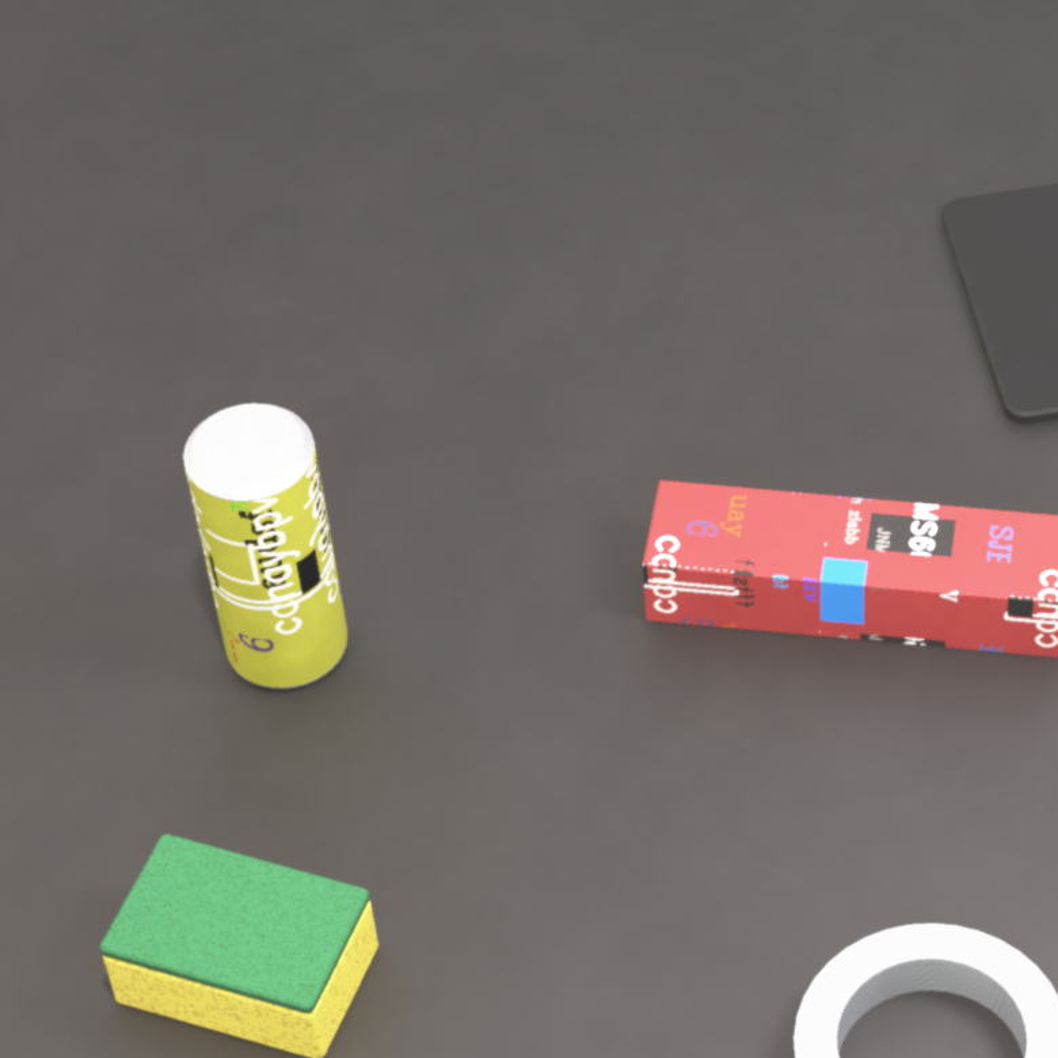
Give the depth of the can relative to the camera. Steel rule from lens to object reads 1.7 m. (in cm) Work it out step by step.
Distance from the camera = 170.0 cm (from the question)
No estimate is needed, so the answer is 170.0 cm.
